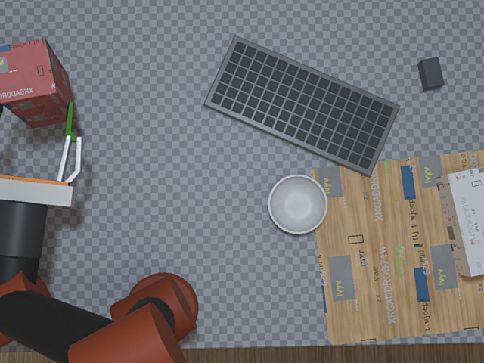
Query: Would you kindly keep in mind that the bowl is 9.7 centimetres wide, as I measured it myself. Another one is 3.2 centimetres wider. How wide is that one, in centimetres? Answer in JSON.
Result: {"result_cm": 12.9}
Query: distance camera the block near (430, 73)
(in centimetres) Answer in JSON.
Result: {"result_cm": 109.6}
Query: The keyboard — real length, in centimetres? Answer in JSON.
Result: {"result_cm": 30.8}
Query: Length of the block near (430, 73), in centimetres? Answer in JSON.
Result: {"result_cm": 5.2}
